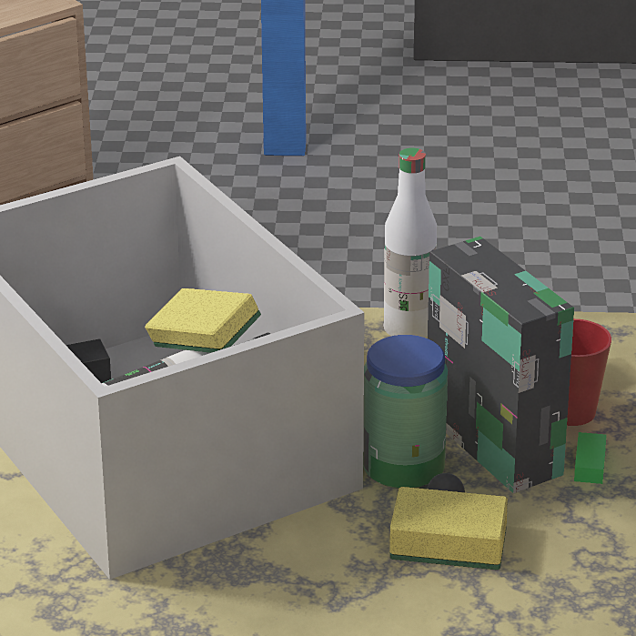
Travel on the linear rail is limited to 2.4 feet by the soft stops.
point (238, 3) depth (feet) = 18
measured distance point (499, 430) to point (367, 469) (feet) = 0.5
